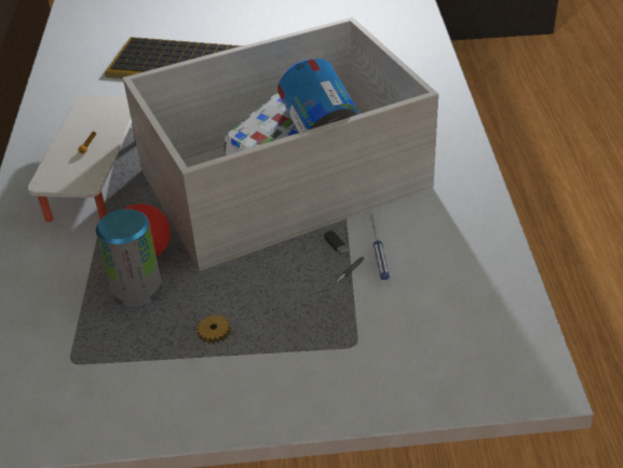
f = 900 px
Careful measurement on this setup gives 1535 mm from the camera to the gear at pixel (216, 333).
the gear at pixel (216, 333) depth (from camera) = 1535 mm
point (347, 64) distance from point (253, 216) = 500 mm
